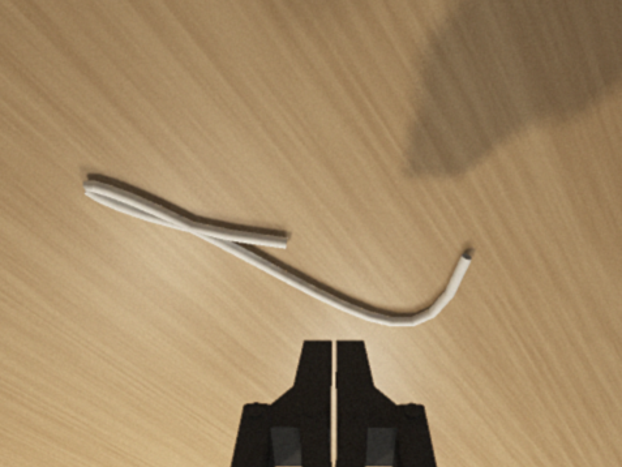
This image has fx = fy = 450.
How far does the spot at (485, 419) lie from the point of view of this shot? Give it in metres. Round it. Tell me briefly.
The depth is 0.26 m.

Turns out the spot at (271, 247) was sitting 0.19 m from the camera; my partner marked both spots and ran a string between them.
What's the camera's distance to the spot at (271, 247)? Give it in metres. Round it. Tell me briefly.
That's 0.19 m.

